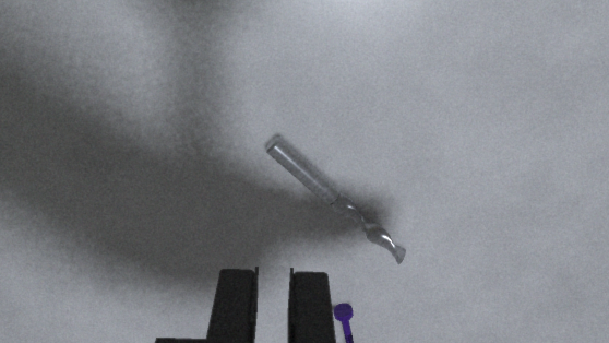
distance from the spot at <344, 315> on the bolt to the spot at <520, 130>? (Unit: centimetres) The direct distance between the spot at <344, 315> on the bolt and the spot at <520, 130> works out to 11.5 centimeters.
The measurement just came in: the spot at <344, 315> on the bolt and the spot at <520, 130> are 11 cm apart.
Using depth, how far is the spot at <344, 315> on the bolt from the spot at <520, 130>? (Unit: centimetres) The direct distance between the spot at <344, 315> on the bolt and the spot at <520, 130> works out to 11 centimeters.
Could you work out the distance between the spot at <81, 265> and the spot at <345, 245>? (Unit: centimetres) A straight line from the spot at <81, 265> to the spot at <345, 245> would be 12.1 centimeters long.
